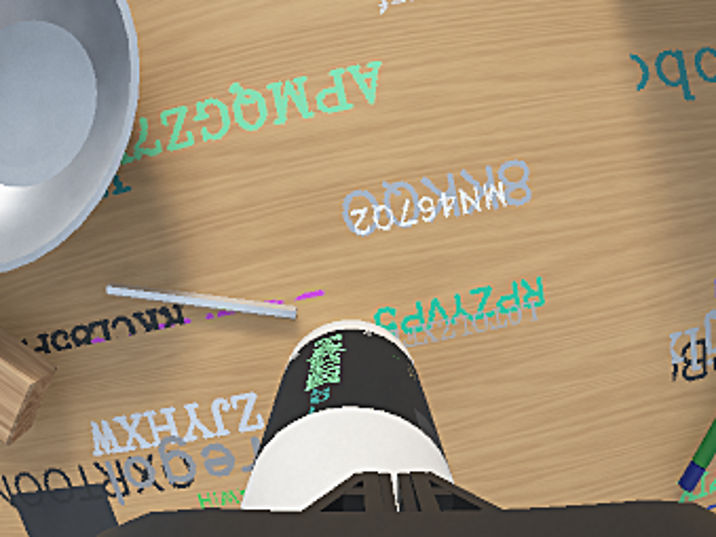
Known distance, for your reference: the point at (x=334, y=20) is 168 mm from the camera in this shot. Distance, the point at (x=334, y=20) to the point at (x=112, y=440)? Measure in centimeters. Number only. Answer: 14.3
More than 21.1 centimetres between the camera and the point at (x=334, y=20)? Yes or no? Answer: No.
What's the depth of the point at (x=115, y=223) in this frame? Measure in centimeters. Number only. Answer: 17.5
